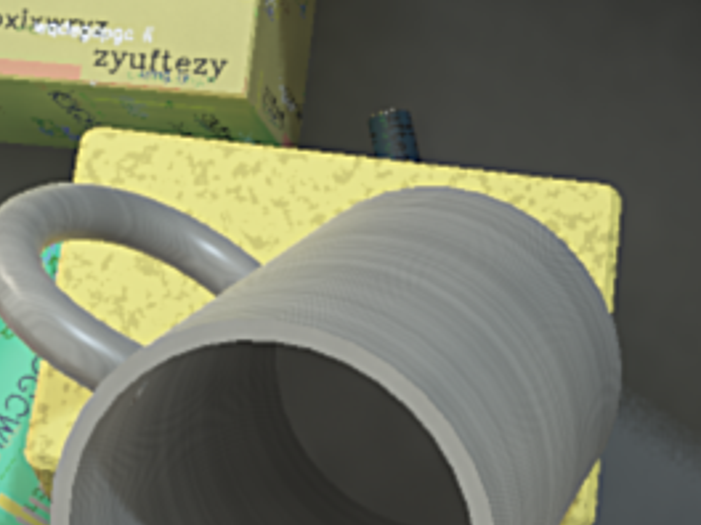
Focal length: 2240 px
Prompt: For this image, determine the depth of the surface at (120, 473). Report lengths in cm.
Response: 34.4 cm

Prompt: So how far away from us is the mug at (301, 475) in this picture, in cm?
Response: 40.9 cm

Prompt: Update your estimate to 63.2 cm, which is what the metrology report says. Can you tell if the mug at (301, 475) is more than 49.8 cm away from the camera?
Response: yes

